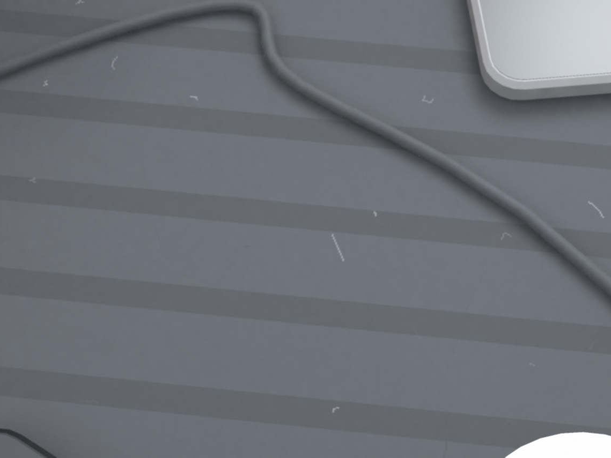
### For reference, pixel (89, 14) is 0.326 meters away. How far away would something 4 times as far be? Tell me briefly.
That comes to 1.304 meters.

